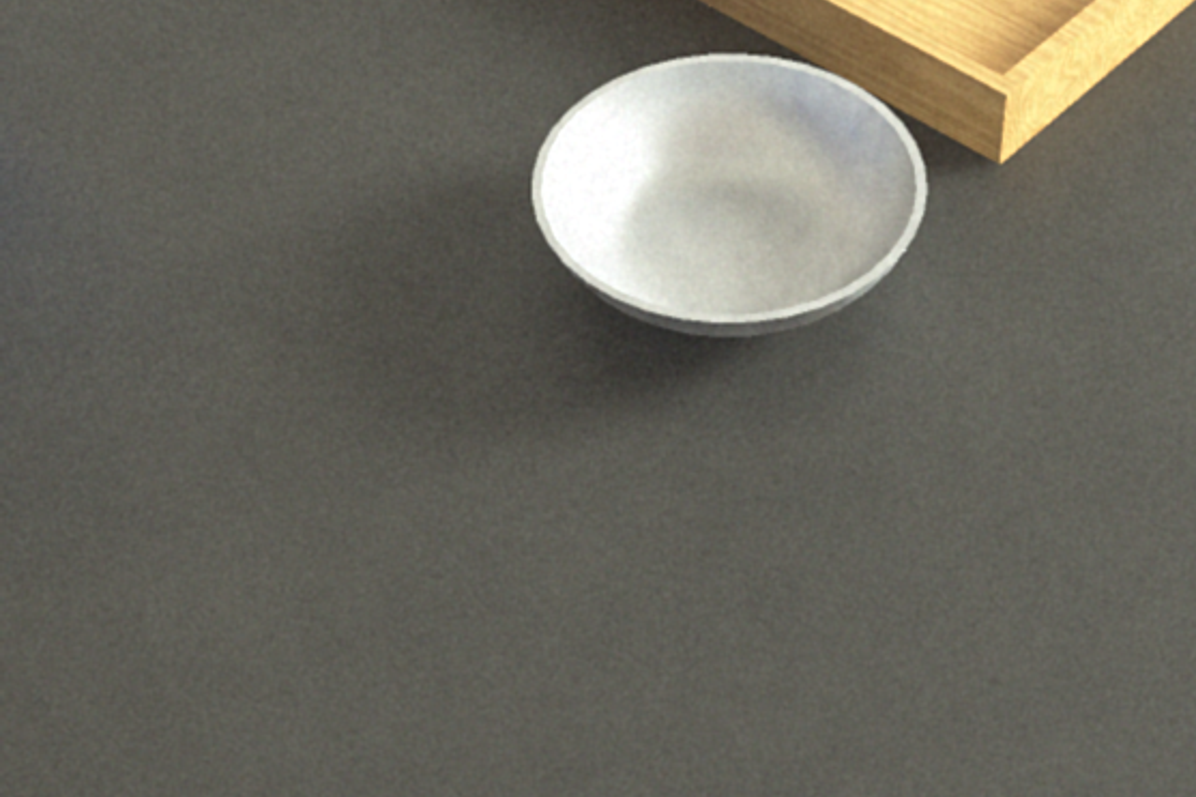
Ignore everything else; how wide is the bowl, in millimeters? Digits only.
117

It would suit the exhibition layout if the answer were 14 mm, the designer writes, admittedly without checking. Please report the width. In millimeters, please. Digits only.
117

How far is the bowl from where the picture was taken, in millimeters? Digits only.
804

